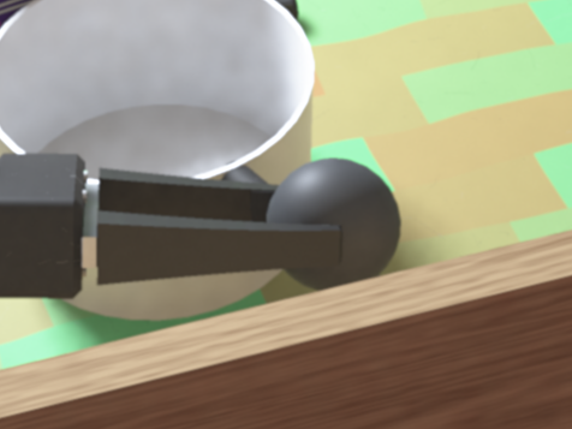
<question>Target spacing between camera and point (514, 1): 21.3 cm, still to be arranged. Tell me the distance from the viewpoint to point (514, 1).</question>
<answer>It's roughly 145.1 cm from the lens.</answer>
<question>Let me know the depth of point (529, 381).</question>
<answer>It's about 73.4 cm away.</answer>
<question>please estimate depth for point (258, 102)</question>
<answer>Close to 134 cm.</answer>
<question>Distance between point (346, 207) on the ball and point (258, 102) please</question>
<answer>Around 51 cm, point to point.</answer>
